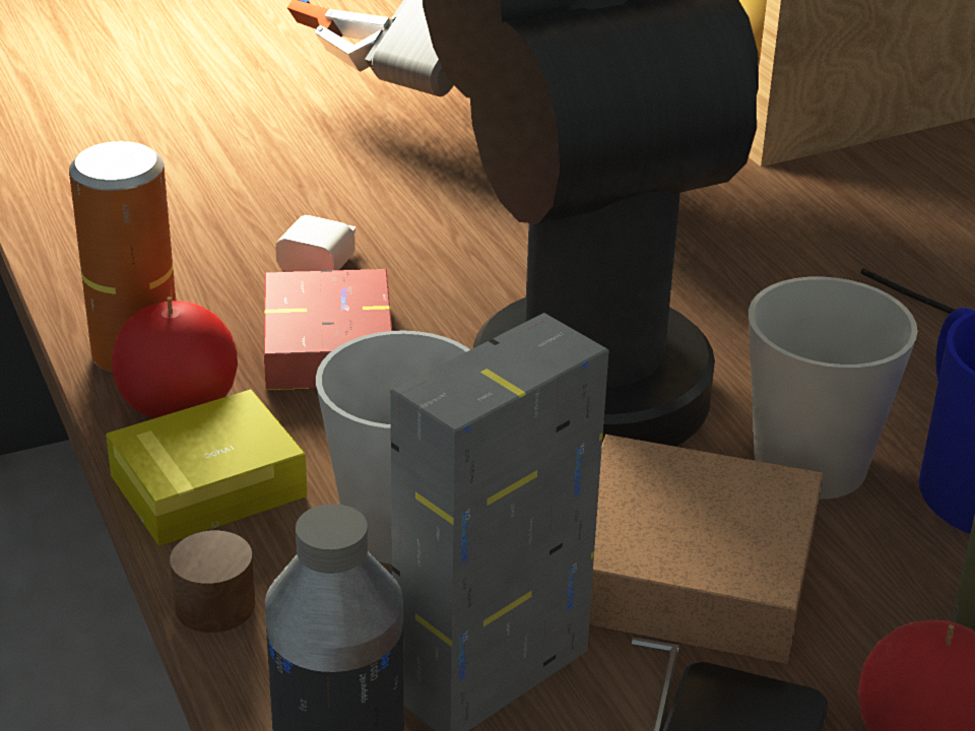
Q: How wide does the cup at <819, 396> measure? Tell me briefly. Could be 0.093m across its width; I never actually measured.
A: roughly 0.079m
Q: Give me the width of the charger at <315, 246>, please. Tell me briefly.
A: 0.051m, roughly.
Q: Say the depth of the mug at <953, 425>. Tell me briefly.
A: Maybe 0.959m.
